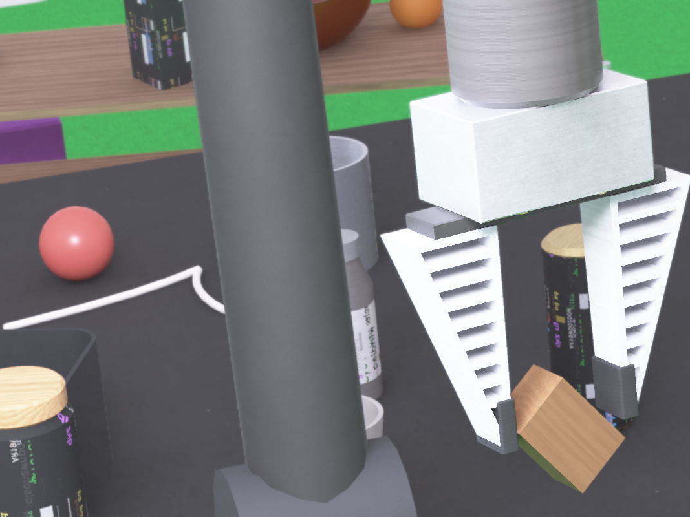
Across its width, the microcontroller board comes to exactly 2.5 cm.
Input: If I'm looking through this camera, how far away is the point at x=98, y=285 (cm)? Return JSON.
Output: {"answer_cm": 233}
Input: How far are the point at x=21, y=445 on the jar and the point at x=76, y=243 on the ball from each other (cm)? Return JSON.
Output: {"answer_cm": 56}
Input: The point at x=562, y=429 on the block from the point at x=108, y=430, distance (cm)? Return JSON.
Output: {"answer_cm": 91}
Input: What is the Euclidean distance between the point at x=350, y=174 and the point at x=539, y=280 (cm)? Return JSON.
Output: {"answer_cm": 16}
